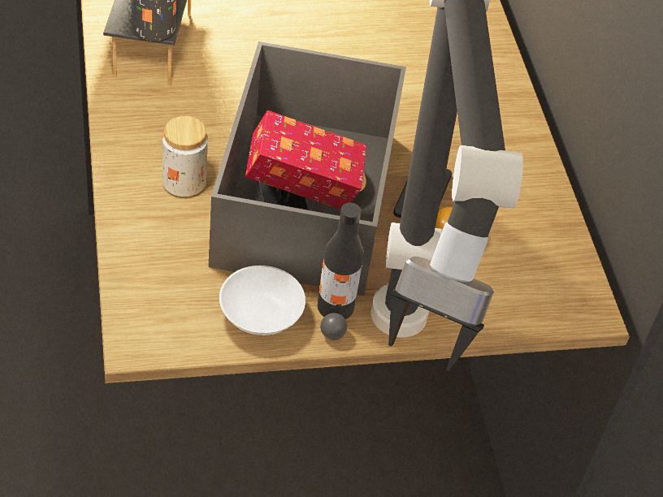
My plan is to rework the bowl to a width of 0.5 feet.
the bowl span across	0.4 feet
